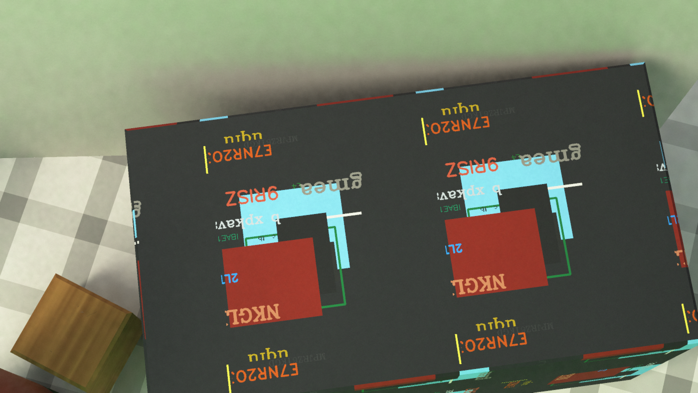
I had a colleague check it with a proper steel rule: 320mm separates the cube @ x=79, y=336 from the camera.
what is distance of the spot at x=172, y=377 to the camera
approximately 264mm
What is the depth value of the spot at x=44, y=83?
approximately 299mm
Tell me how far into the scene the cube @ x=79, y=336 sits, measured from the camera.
320mm
